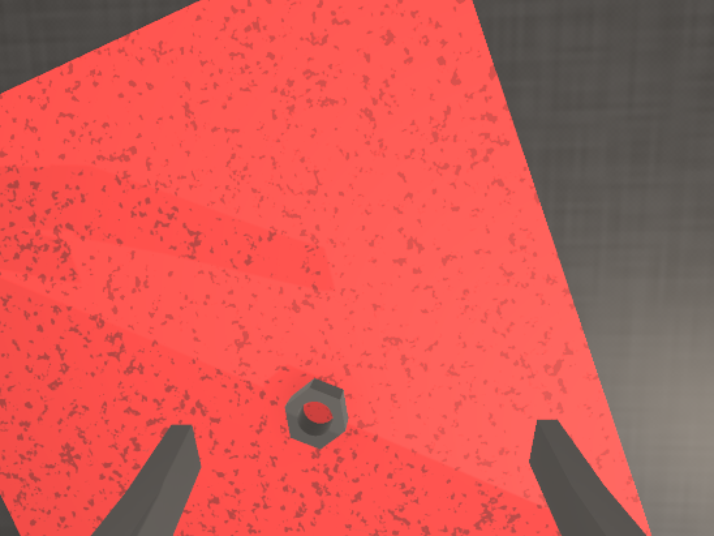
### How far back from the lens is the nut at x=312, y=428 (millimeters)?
Roughly 208 mm.

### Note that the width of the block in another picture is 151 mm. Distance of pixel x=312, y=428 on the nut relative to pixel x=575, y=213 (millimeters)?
Roughly 154 mm.

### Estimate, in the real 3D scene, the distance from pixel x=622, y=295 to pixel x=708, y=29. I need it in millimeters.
Roughly 114 mm.

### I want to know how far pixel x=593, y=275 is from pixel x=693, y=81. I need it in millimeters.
Roughly 89 mm.

